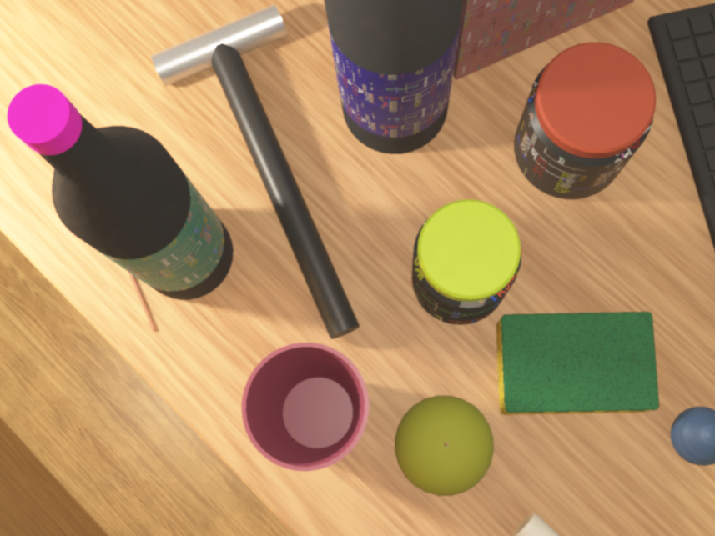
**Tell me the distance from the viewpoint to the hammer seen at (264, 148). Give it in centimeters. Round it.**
The depth is 71 cm.

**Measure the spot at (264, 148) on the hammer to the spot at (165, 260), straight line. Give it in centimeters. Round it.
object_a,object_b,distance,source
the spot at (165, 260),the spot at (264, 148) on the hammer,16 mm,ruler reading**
Roughly 16 cm. The 16 mm figure must have the wrong number or unit.

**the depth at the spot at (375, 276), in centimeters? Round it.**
Approximately 71 cm.

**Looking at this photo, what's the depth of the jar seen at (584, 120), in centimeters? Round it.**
62 cm from the camera.

